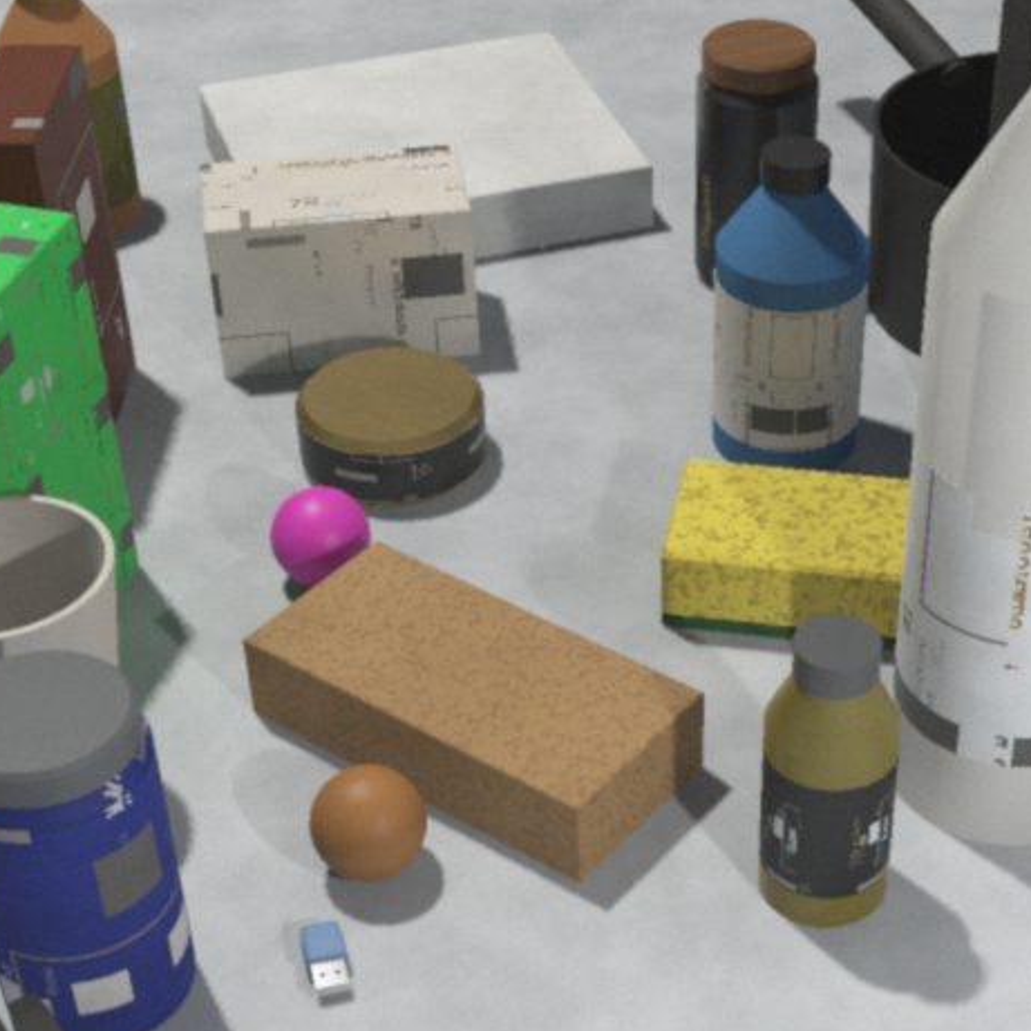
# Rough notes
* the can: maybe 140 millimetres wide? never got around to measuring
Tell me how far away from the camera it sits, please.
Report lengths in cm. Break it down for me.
Actual size ≈ 8.2 cm
Edges: (298, 426), (484, 426)
Size in pixels = 484 - 298 = 186 px
Focal length ≈ 2290 px
Distance from the camera = focal length × actual size / size in pixels = 2290 × 8.2 / 186 = 101.0 cm
